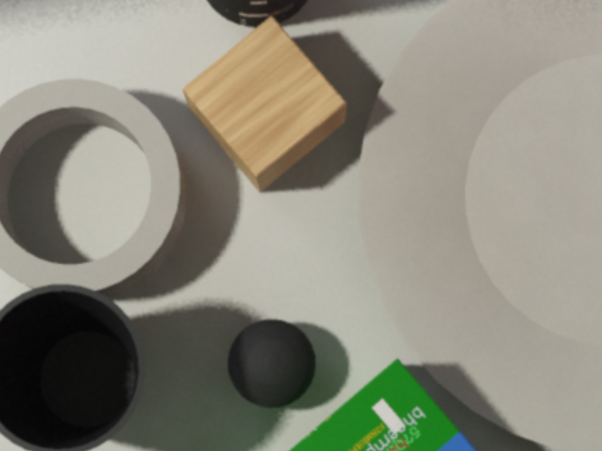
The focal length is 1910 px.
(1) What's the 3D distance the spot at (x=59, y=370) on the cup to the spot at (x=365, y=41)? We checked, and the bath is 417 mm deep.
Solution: 225 mm
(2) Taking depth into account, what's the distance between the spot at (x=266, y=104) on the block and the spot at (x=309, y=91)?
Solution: 21 mm
